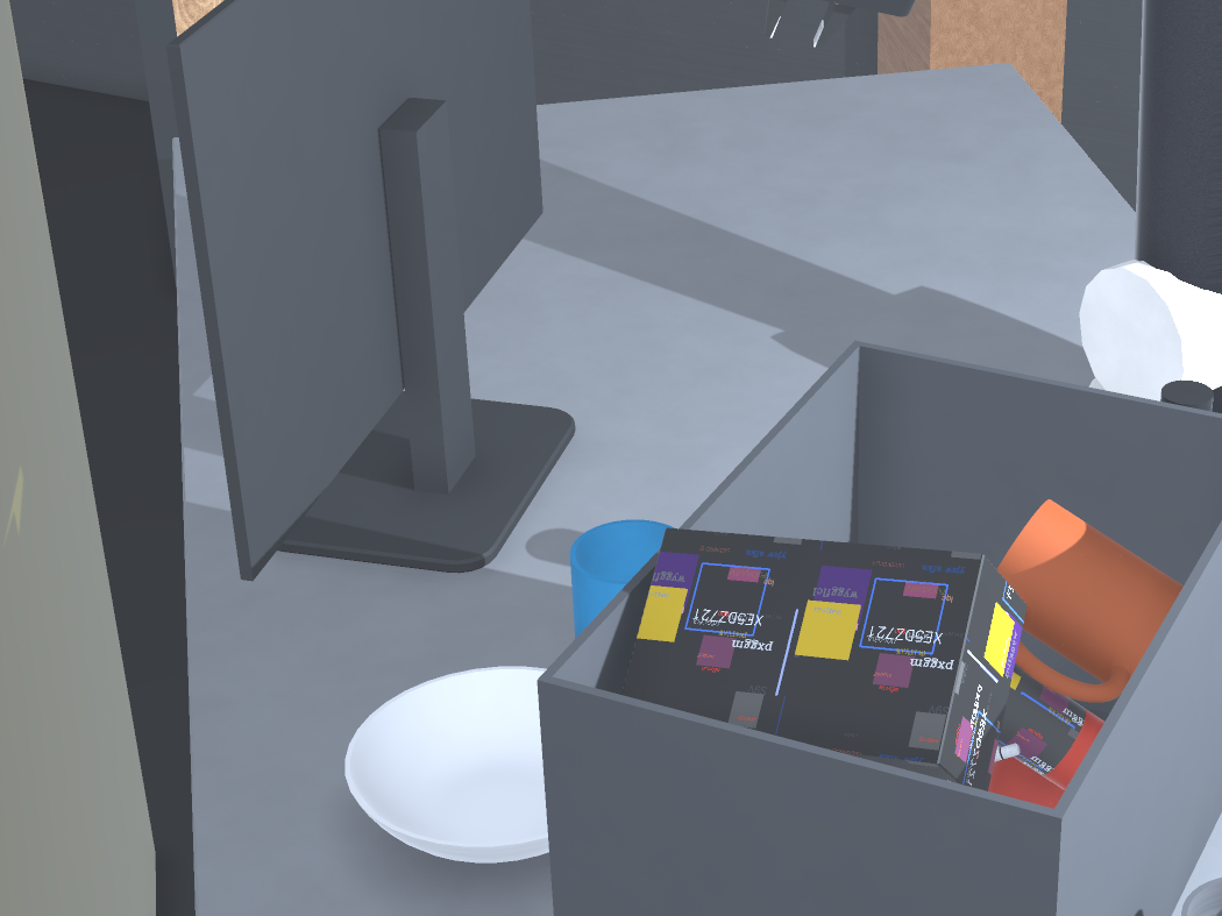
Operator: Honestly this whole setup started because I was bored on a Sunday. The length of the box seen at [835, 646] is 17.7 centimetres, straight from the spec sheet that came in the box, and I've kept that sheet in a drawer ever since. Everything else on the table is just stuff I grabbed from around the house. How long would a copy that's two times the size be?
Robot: It works out to 35.4 centimetres.
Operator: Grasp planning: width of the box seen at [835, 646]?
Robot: 9.7 centimetres wide.
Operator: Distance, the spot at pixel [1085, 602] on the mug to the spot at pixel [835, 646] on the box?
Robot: It comes to 20.6 centimetres.
